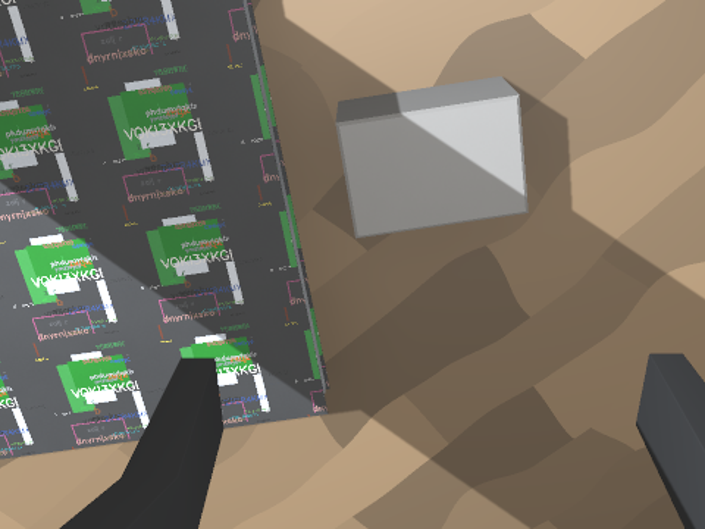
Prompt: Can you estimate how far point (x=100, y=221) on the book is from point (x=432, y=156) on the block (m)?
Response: 0.124

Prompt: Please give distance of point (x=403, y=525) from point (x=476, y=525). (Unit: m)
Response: 0.035

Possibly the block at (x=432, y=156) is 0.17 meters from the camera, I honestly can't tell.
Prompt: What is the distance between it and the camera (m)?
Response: 0.259

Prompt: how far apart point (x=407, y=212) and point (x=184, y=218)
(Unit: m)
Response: 0.083

